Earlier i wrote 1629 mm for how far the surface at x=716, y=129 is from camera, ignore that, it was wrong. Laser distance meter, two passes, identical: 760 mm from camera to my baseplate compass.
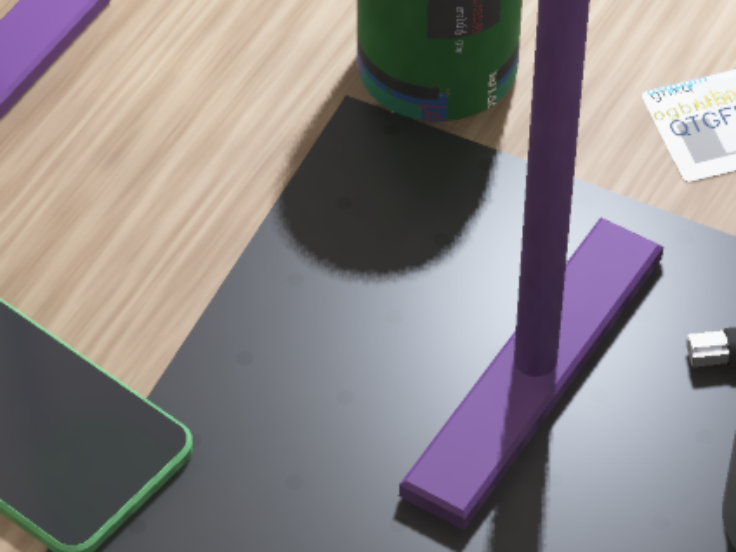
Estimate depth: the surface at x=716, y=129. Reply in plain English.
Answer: The range from the camera to the surface at x=716, y=129 is 1224 mm.
